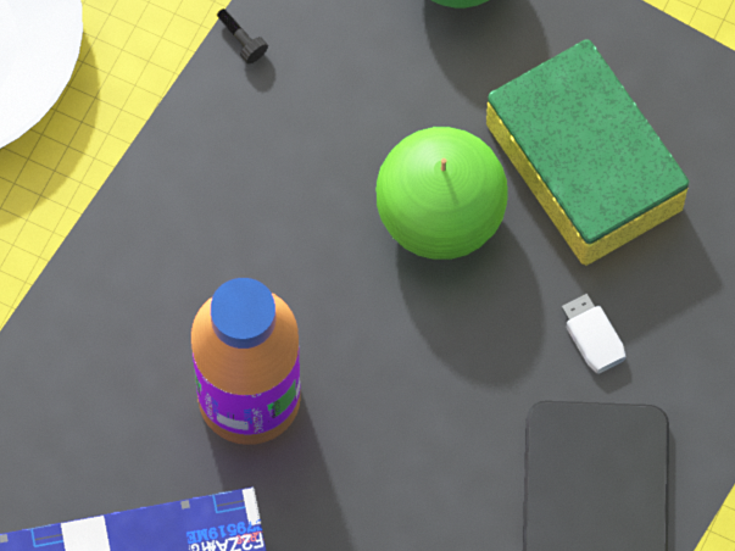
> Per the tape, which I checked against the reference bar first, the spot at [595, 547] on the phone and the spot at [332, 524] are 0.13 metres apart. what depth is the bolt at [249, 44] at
The depth is 1.82 metres.
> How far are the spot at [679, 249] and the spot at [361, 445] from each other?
It comes to 0.19 metres.
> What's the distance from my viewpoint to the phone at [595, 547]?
That's 1.73 metres.
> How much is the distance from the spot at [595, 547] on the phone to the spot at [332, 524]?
0.13 metres, going by the figure you gave.
